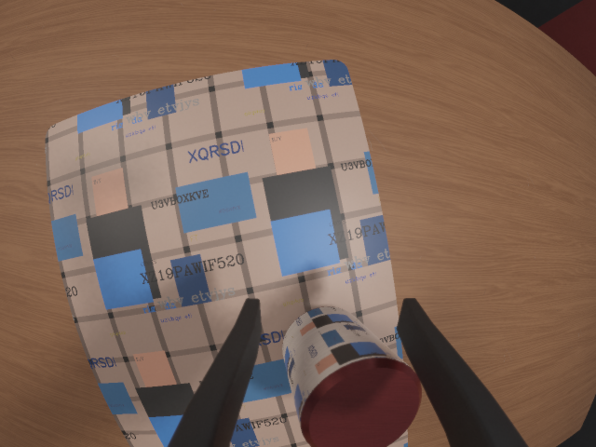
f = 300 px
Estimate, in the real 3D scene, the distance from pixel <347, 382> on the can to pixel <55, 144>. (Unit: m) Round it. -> 0.31
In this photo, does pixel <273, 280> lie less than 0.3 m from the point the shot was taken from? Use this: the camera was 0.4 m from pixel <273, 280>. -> no
